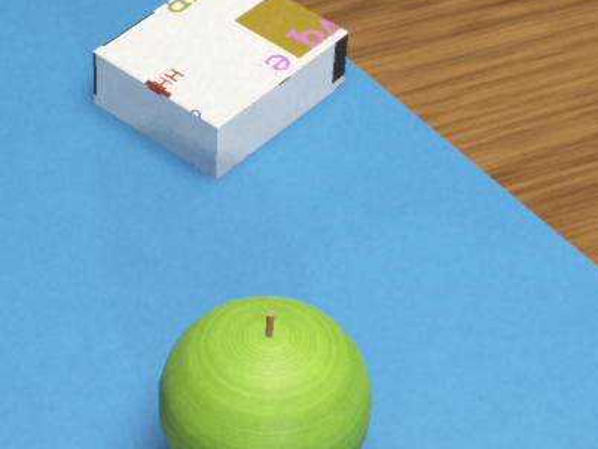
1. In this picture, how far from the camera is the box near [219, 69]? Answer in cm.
Around 78.2 centimetres.
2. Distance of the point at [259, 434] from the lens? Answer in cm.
The camera is 61.7 centimetres from the point at [259, 434].
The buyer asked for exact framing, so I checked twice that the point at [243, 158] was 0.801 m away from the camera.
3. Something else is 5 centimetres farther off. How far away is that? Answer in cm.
That comes to 85.1 centimetres.
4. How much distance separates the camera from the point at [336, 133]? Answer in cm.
81.7 centimetres from the camera.
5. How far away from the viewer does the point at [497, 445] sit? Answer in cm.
The camera is 70 centimetres from the point at [497, 445].
